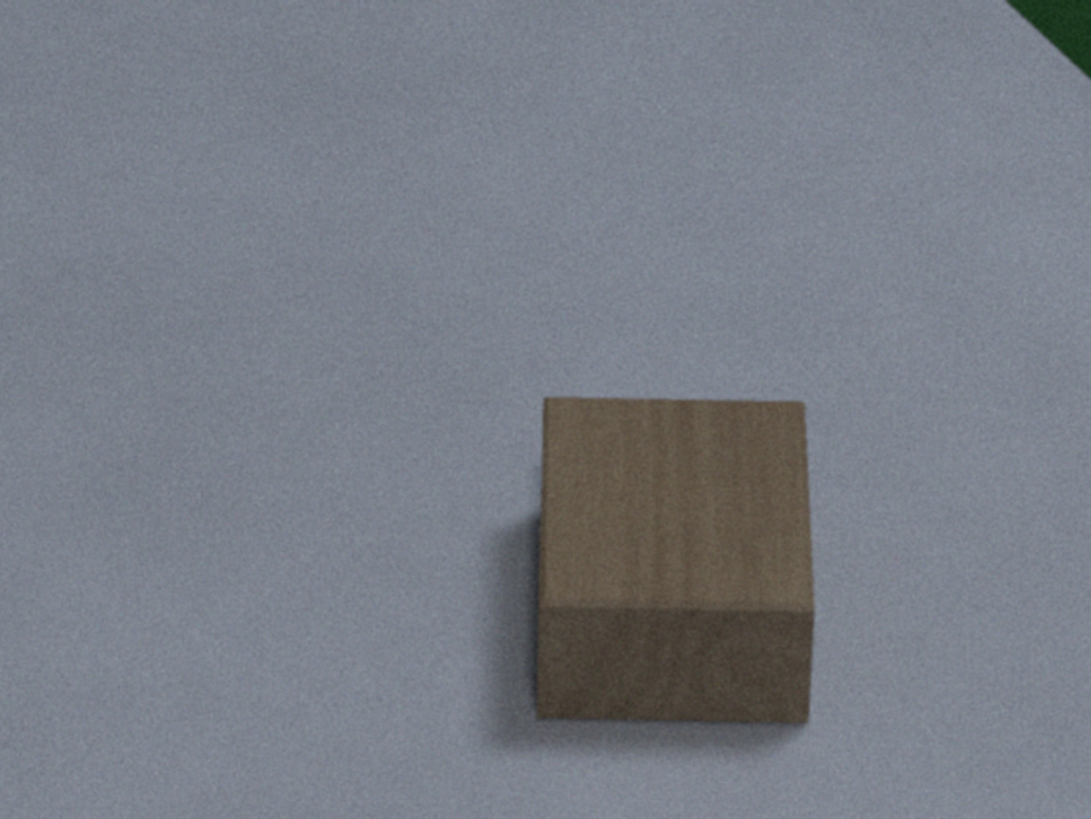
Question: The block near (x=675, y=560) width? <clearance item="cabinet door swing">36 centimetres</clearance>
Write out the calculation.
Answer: Depth ~ 68.1 cm
Edges: (539, 557), (811, 562)
Apparent size = sqrt((811 - 539)**2 + (562 - 557)**2) = 272 px
Focal length ~ 5520 px
Physical size = depth * apparent size / focal length = 68.1 * 272 / 5520 = 3.4 cm
